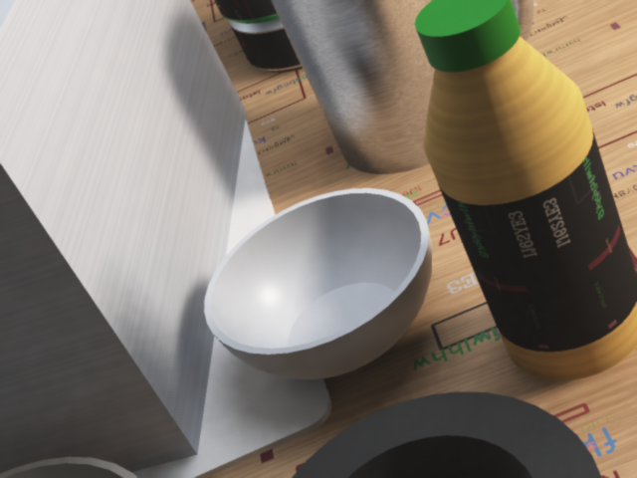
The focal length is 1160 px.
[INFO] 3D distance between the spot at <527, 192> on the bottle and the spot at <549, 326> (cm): 6
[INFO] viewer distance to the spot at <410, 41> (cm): 52
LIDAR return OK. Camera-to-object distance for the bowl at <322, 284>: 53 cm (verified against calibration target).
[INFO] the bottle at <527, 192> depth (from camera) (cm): 39
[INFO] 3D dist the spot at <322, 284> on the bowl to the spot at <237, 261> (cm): 4
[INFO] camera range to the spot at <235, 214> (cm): 62
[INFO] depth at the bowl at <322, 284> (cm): 53
